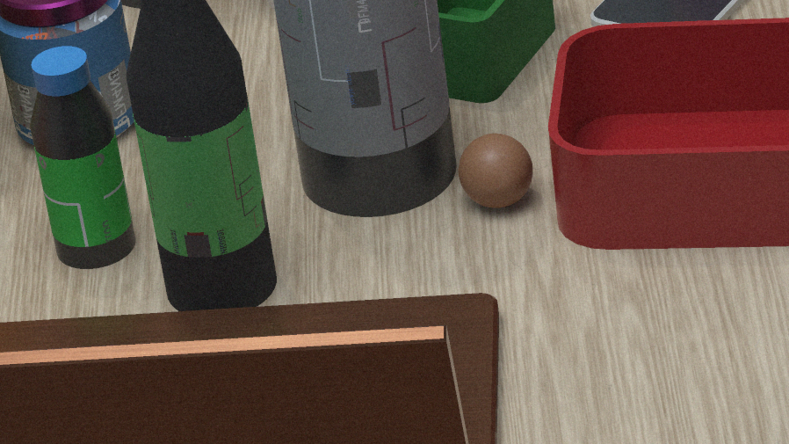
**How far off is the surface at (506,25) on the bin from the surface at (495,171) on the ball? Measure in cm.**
roughly 14 cm

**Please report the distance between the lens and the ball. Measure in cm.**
roughly 153 cm

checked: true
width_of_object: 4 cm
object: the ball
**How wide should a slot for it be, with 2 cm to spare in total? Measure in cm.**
6 cm

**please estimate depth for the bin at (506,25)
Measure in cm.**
roughly 165 cm

